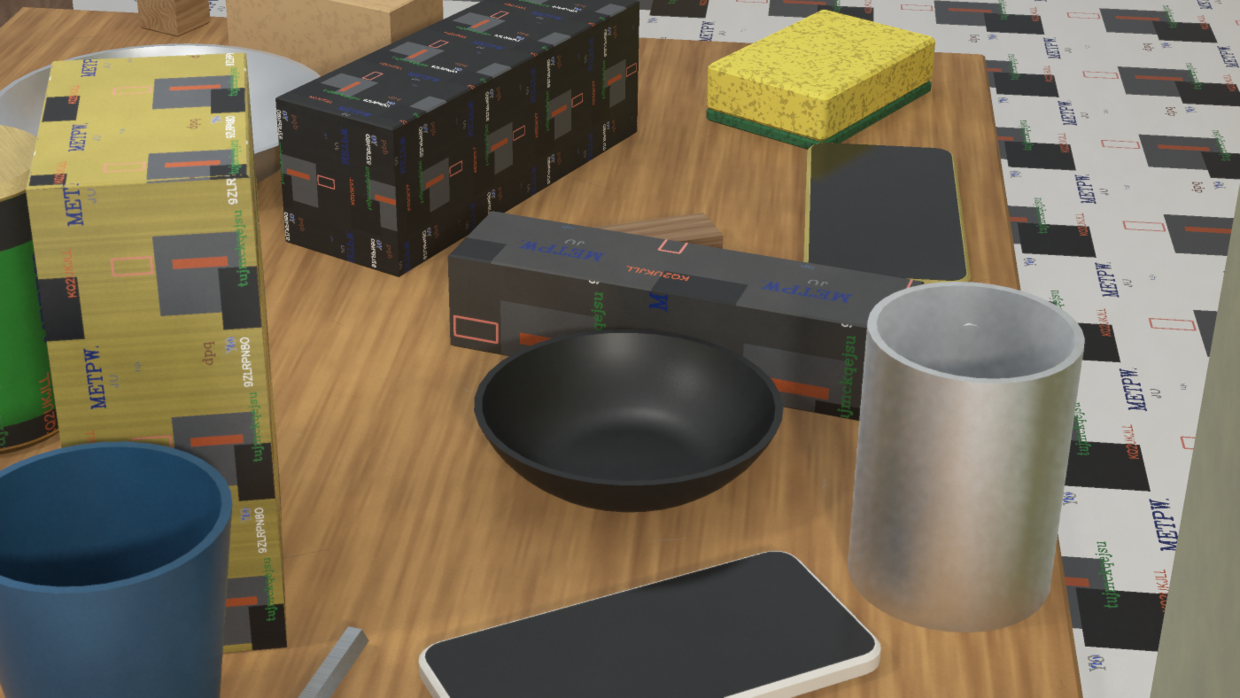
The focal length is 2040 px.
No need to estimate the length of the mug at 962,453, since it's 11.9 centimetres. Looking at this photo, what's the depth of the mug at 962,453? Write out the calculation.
True size ≈ 11.9 cm, as given
Edges: (946, 631), (980, 284)
Size in the image = √((980 - 946)² + (631 - 284)²) = 349 px
Distance = focal length · true size / size in the image = 2040 · 11.9 / 349 = 69.6 cm
